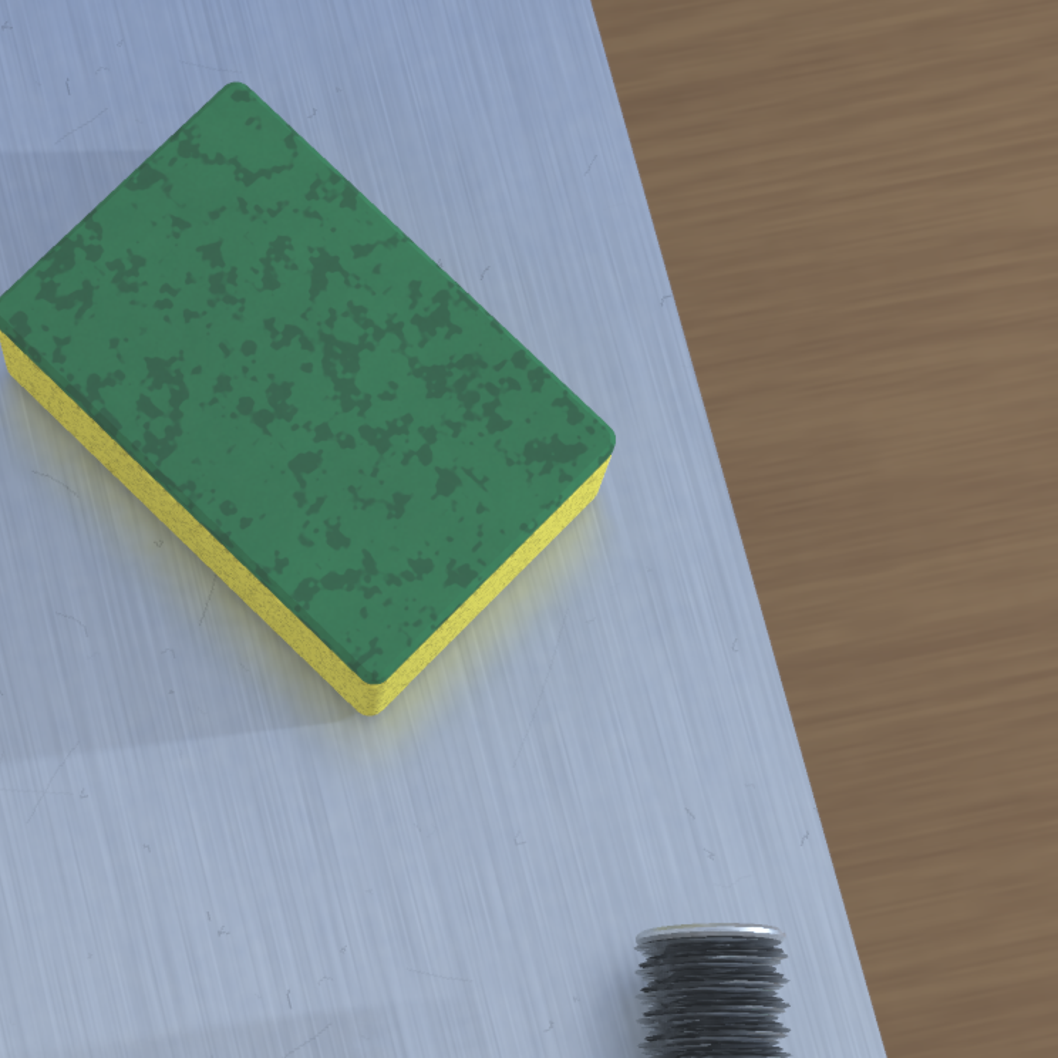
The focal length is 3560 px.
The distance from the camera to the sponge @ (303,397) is 61 centimetres.
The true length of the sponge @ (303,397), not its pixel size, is 10 centimetres.
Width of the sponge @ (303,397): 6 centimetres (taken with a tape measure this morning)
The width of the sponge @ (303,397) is 6 centimetres.
